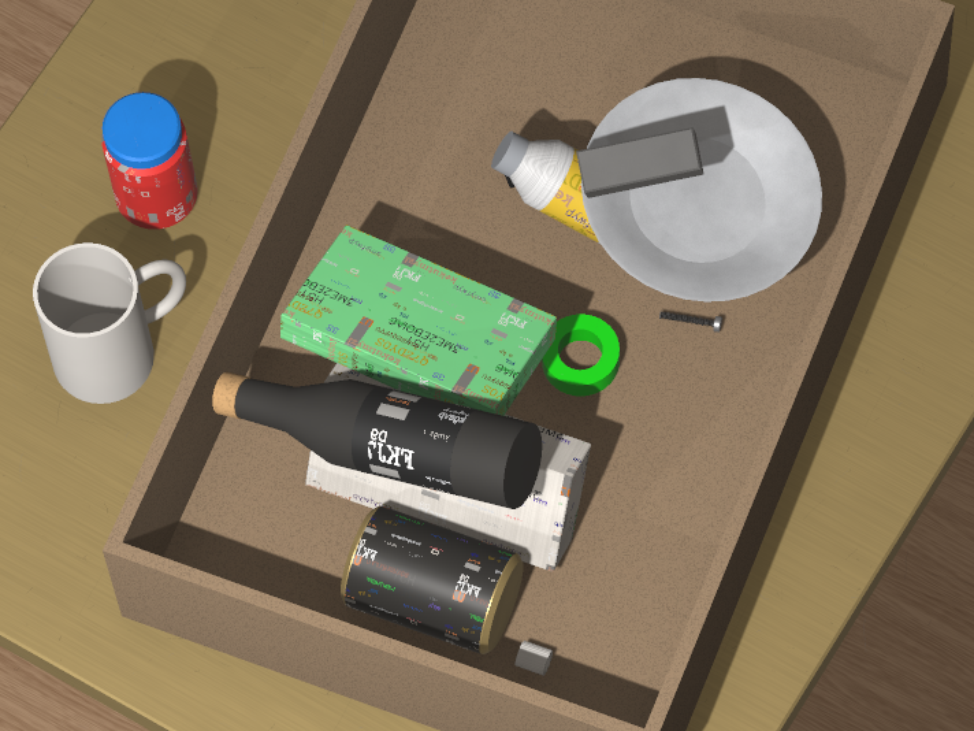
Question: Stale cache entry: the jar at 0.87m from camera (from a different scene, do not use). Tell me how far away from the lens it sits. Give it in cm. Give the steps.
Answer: True size ≈ 5.8 cm
Endpoints: (109, 170), (189, 151)
Size in the image = √((189 − 109)² + (170 − 151)²) = 82 px
Focal length ≈ 4840 px
Distance = focal length × true size ÷ size in the image = 4840 × 5.8 ÷ 82 = 342.3 cm
